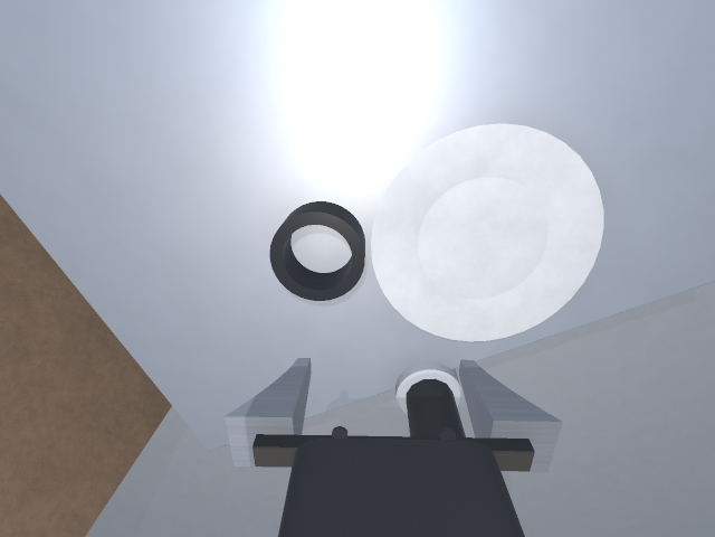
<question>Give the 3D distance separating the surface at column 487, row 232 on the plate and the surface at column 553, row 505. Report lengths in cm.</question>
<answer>Roughly 187.8 cm.</answer>
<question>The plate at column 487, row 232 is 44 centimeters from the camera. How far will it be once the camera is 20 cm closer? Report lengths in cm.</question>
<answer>24 cm.</answer>
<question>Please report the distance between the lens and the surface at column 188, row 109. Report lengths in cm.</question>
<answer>Roughly 40.2 cm.</answer>
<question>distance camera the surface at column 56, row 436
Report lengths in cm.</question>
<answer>Roughly 58.1 cm.</answer>
